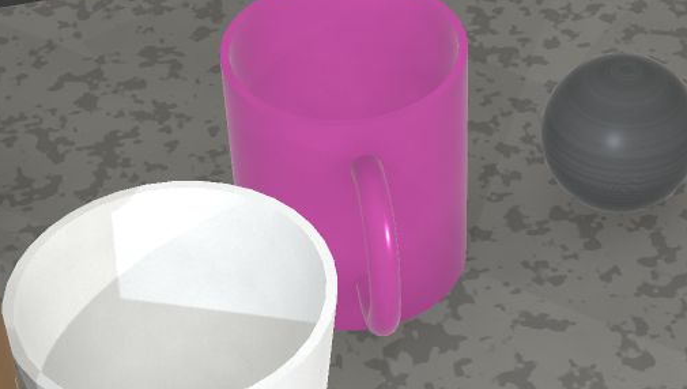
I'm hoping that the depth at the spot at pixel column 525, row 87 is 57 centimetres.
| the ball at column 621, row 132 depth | 59 centimetres |
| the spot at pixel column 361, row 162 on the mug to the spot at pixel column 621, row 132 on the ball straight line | 11 centimetres |
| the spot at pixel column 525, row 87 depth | 69 centimetres |
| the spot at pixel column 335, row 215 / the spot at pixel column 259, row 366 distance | 6 centimetres |
